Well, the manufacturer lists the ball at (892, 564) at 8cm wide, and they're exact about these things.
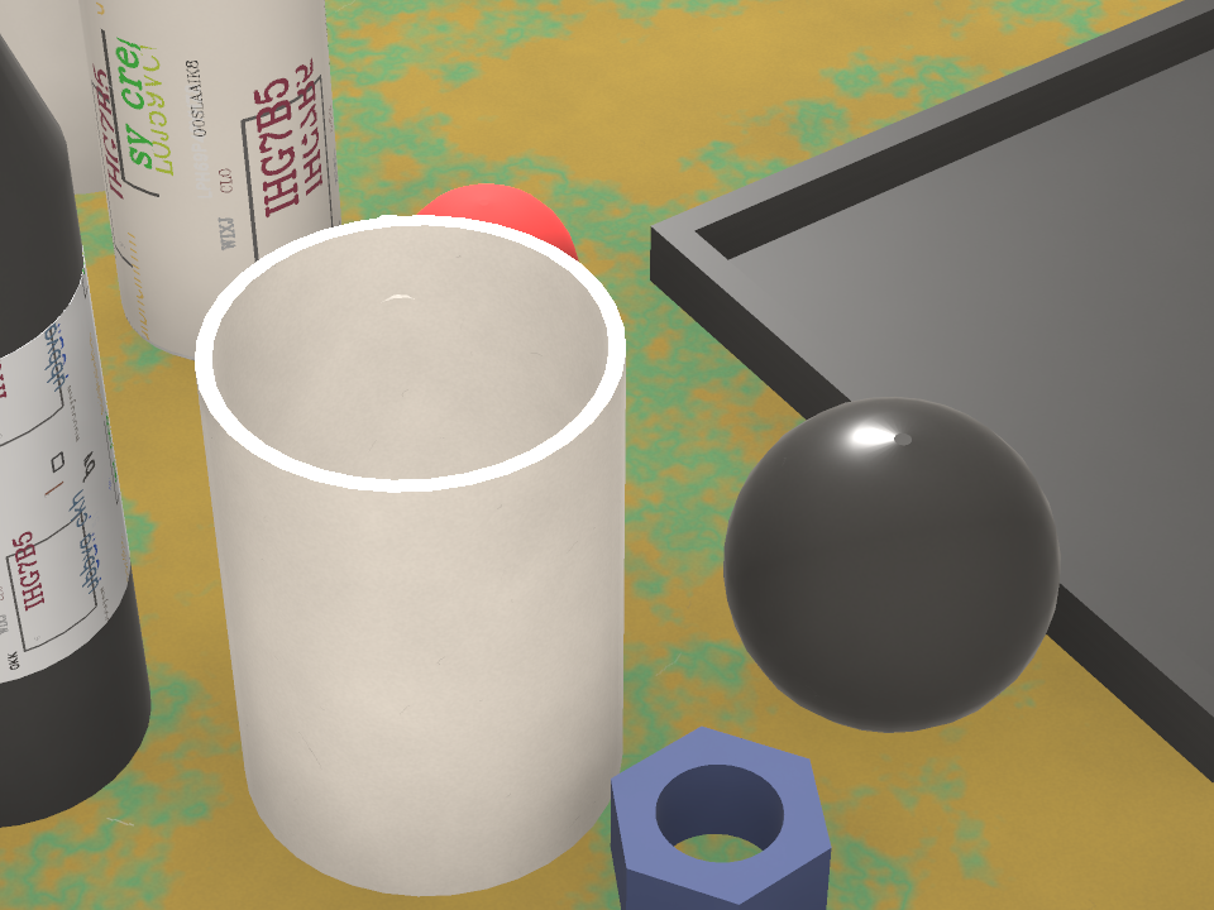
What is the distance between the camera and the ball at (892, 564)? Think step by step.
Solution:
Actual span = 8.0 cm (your figure)
Endpoints: (723, 564), (1060, 564)
Span in the image = 1060 − 723 = 337 px
Focal length ≈ 2860 px
Depth = focal length × actual span ÷ span in the image = 2860 × 8.0 ÷ 337 = 67.9 cm
